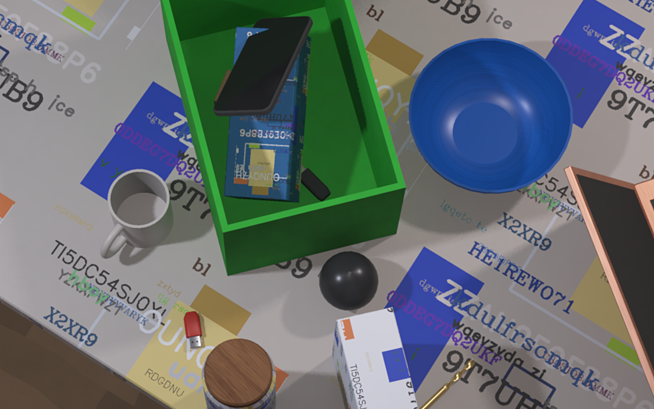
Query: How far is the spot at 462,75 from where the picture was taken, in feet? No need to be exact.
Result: 7
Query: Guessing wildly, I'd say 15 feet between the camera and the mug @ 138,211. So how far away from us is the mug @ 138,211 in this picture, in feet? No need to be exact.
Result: 7
